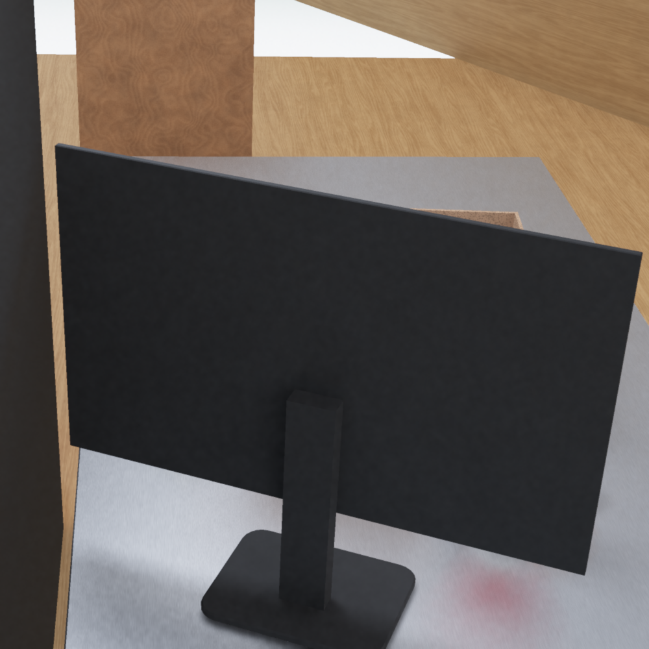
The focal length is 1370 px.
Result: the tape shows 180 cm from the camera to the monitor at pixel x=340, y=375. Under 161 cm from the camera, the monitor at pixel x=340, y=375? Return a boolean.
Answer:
False
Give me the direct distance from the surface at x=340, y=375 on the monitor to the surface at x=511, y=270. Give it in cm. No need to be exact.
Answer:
29 cm
